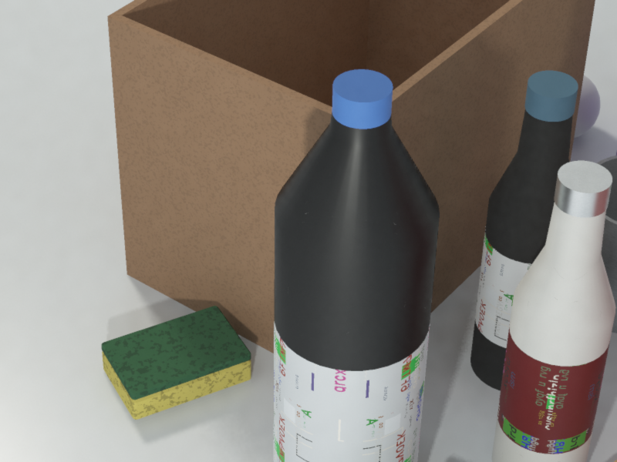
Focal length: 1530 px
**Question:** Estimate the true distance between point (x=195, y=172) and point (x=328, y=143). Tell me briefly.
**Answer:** Around 250 millimeters.

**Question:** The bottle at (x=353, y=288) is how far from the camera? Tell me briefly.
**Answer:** Its depth is about 792 millimeters.

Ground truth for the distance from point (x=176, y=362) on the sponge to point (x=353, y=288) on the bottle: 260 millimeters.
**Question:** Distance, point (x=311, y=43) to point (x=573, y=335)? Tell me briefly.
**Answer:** I get 410 millimeters.

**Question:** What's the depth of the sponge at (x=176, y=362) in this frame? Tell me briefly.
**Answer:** 1023 millimeters.

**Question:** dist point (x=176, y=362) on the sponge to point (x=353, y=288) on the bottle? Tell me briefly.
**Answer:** According to the information above, 260 millimeters.

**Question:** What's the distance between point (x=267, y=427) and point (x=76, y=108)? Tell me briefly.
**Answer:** I get 407 millimeters.

